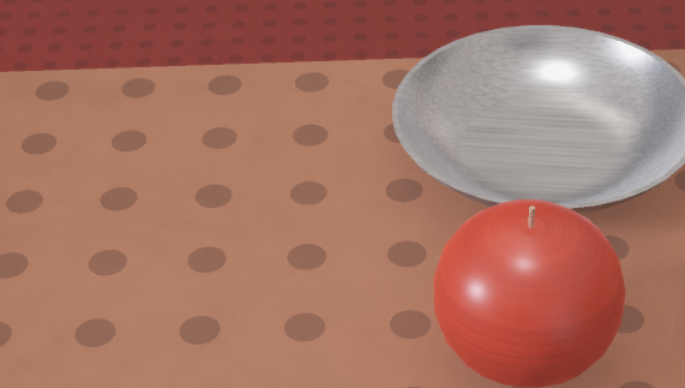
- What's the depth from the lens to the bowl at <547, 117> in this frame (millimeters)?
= 853
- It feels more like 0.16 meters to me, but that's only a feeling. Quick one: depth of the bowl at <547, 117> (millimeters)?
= 853
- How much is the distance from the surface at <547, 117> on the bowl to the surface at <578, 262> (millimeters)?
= 203
